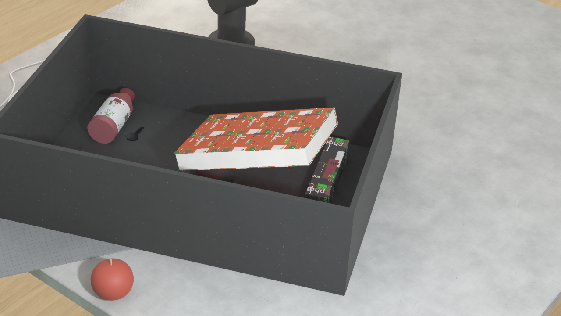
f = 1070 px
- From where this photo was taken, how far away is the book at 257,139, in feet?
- 5.7 ft
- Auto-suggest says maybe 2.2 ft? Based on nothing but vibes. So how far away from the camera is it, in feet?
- 5.7 ft
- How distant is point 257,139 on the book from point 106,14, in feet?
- 2.4 ft
